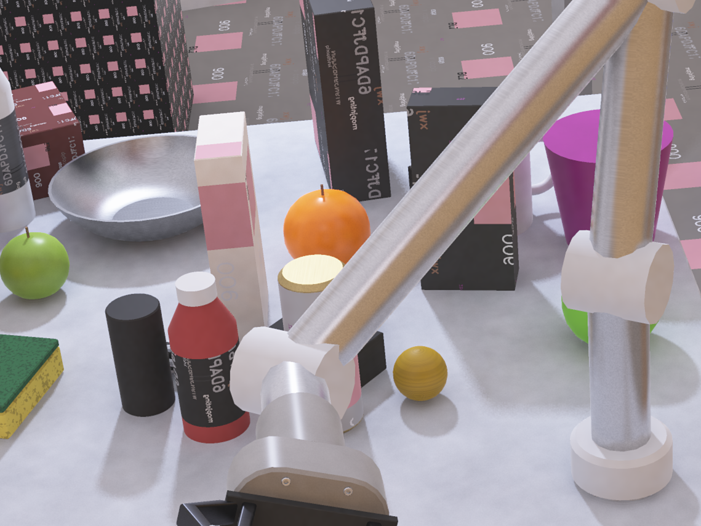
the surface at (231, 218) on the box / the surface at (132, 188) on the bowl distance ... 1 ft
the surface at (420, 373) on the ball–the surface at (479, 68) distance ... 10 ft
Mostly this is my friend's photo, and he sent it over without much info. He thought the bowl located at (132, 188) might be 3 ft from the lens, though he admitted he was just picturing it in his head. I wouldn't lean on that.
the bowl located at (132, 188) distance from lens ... 6 ft
